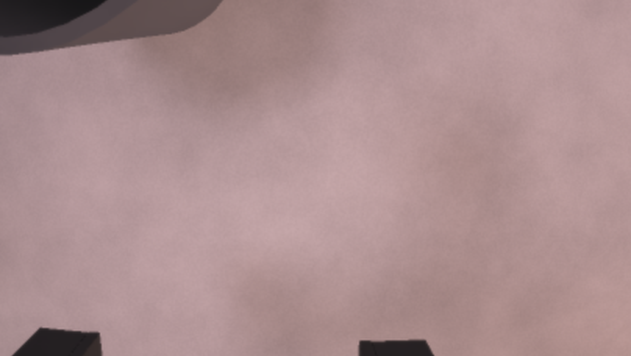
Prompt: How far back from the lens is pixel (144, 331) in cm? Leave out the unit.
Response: 19.3

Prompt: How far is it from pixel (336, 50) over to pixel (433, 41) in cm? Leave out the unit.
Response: 3.2

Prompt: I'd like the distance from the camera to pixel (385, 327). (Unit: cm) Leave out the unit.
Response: 19.4

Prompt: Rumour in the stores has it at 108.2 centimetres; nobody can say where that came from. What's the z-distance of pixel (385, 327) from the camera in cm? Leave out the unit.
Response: 19.4

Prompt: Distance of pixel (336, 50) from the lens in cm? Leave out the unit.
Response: 17.7

